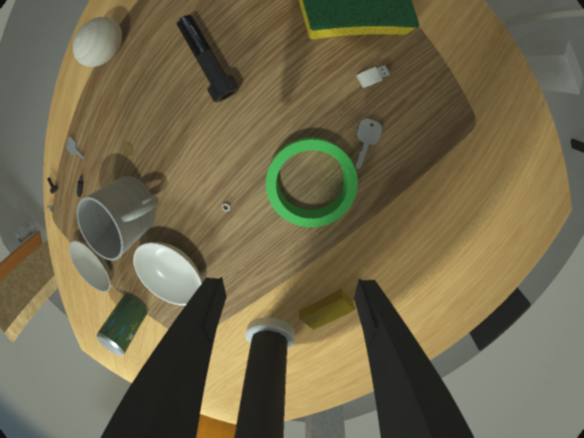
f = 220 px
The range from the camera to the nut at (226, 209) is 269 mm.
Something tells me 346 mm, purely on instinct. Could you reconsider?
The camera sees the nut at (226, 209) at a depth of 269 mm.
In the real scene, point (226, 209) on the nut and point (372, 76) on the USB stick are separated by 228 mm, point to point.
